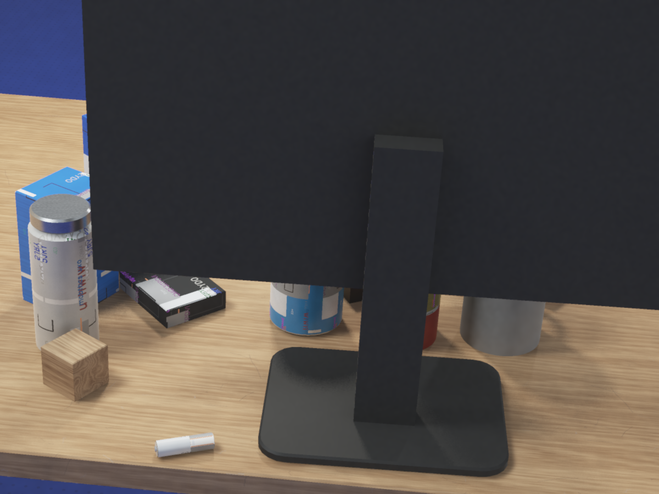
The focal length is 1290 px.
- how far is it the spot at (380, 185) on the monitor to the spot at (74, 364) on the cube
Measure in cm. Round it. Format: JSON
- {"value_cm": 33}
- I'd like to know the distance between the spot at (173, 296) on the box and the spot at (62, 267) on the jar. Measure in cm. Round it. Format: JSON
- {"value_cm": 16}
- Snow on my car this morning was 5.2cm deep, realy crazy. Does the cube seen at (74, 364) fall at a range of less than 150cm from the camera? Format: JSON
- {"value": true}
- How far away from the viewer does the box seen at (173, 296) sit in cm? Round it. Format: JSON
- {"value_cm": 130}
